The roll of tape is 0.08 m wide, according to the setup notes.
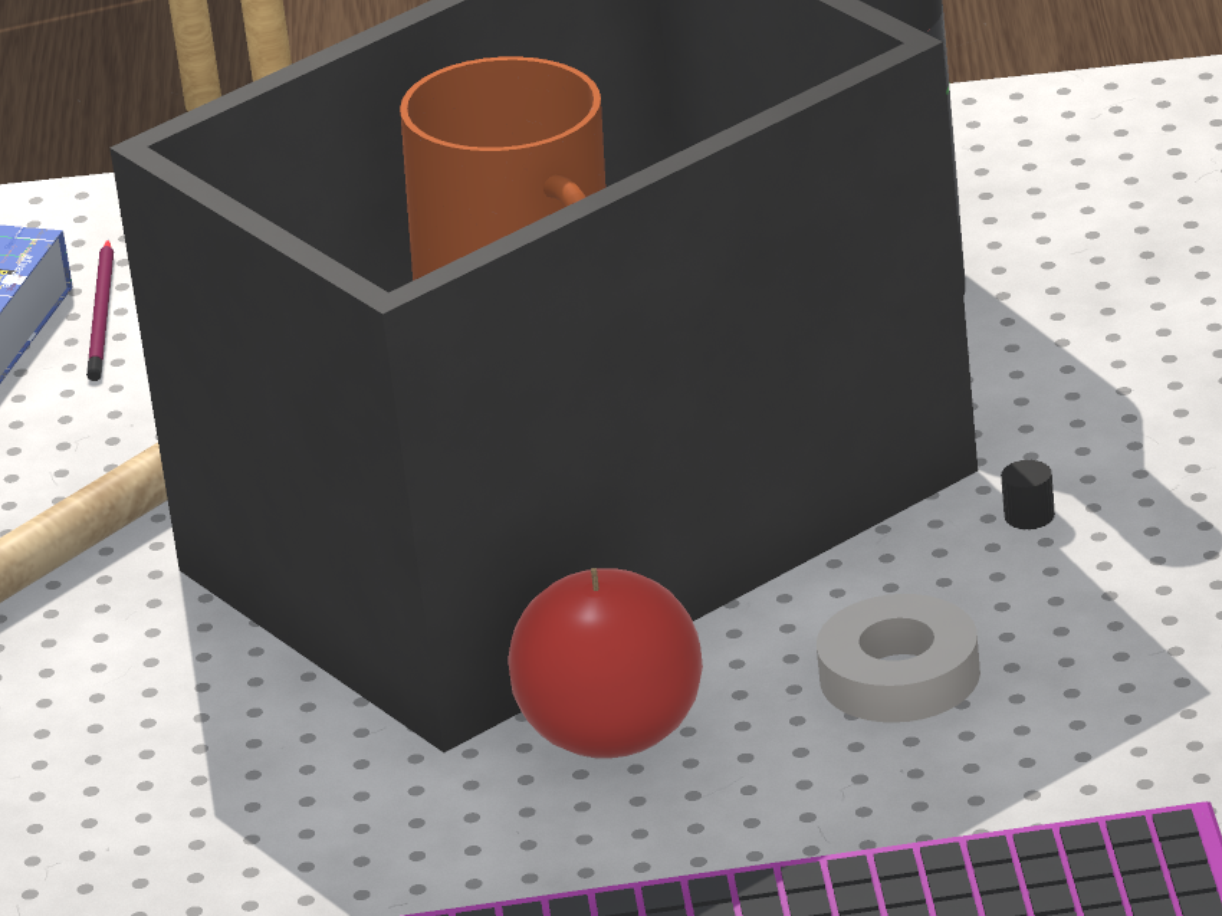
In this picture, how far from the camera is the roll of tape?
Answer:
3.09 m
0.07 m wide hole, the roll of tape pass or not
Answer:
no
